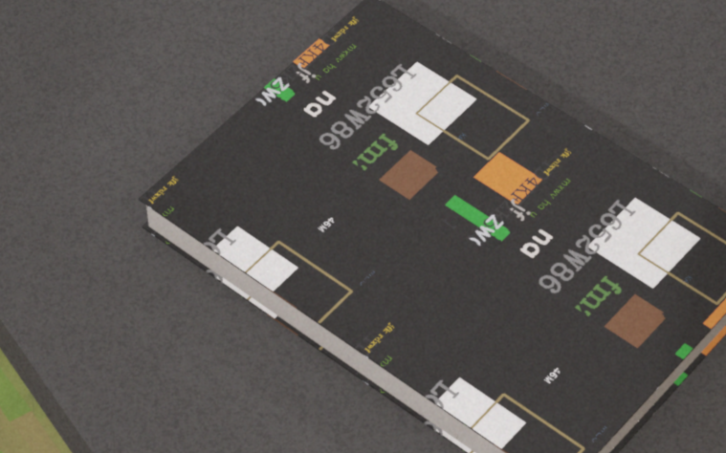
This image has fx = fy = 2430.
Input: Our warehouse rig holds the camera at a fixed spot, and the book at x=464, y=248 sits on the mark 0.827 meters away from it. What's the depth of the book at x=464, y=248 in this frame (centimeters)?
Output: 82.7 centimeters
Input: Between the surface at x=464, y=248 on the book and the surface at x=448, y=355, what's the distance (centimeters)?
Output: 4.4 centimeters
